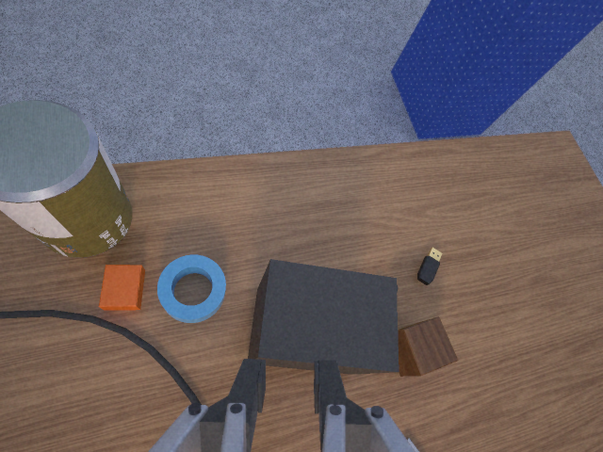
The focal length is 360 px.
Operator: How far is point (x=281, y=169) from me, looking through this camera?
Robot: ~0.375m
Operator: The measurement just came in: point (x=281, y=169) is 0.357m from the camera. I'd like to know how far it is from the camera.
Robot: 0.357m
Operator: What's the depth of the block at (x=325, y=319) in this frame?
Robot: ~0.221m
